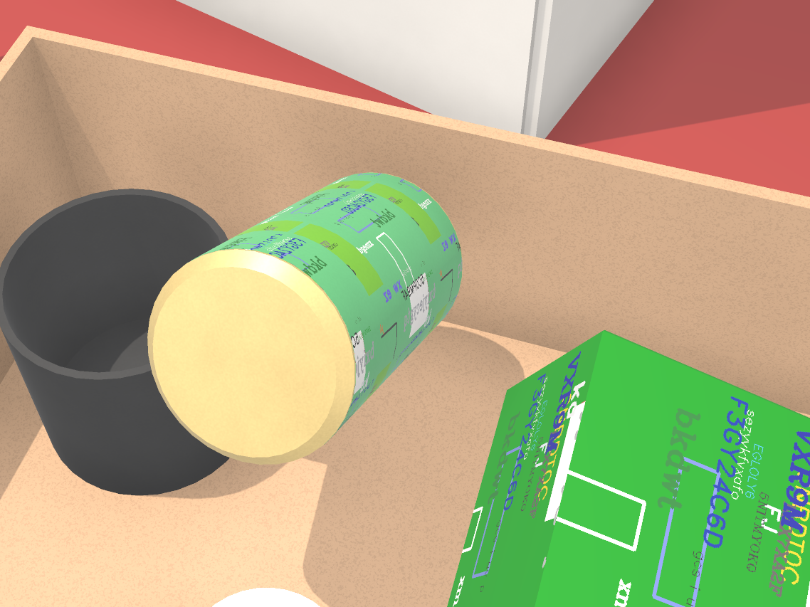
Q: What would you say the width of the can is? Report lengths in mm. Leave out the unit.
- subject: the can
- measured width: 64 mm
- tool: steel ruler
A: 64
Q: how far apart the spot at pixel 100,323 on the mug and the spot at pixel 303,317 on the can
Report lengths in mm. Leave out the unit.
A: 205
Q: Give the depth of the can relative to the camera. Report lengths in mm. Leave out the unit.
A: 342
